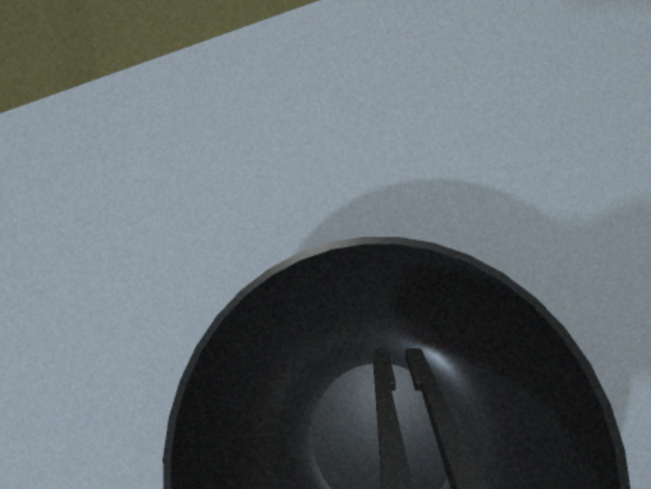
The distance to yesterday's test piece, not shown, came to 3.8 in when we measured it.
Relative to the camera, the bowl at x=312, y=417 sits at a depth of 8 in.
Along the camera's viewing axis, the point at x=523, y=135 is 9.1 in out.
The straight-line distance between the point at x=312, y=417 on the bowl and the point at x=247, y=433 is 1.2 in.
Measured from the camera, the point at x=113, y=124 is 10.6 in away.
